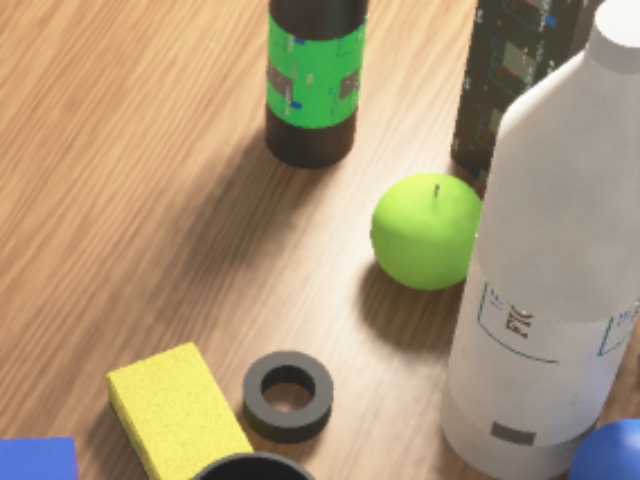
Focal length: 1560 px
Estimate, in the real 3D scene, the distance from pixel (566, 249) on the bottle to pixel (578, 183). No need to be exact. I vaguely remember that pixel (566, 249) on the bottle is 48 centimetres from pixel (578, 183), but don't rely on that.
4 centimetres.

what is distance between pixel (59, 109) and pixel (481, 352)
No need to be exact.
38 centimetres.

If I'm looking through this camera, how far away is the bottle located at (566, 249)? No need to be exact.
72 centimetres.

